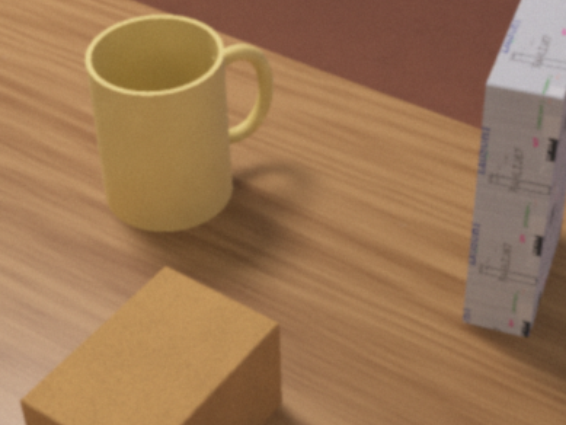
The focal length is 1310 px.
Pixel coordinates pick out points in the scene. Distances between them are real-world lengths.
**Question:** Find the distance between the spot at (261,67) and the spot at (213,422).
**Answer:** roughly 25.9 cm

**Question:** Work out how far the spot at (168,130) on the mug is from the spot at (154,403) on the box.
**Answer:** roughly 19.4 cm

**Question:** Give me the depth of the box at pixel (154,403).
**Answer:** roughly 63.1 cm

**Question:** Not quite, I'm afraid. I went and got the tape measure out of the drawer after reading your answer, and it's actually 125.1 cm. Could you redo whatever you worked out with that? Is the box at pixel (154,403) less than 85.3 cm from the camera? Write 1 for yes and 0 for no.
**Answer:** 0

